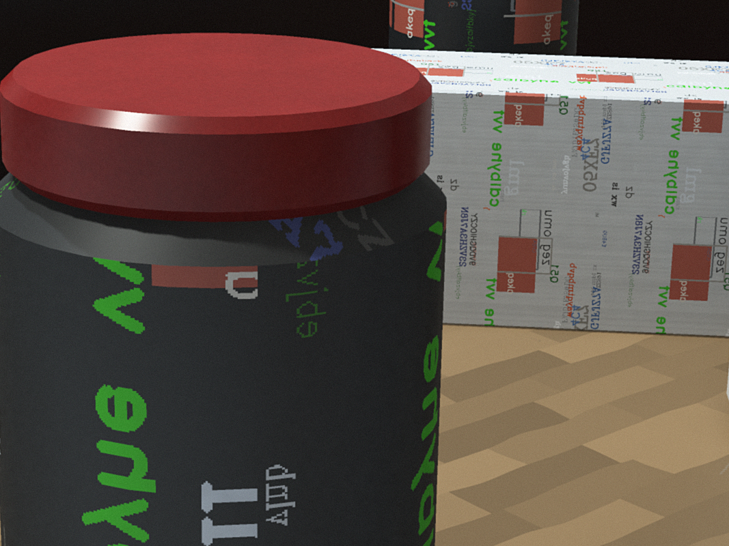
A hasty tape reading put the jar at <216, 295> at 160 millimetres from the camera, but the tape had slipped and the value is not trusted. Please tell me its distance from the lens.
248 millimetres.

